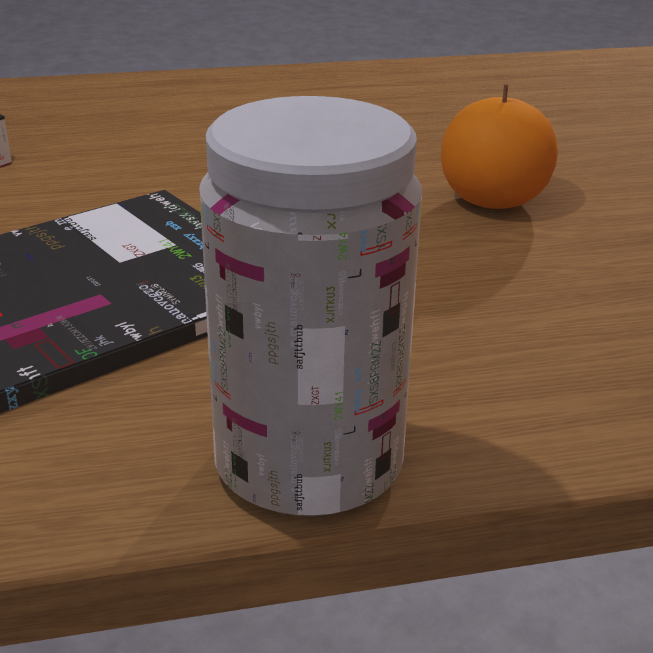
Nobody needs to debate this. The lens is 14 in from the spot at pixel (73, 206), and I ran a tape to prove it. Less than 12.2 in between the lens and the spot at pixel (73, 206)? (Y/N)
N.
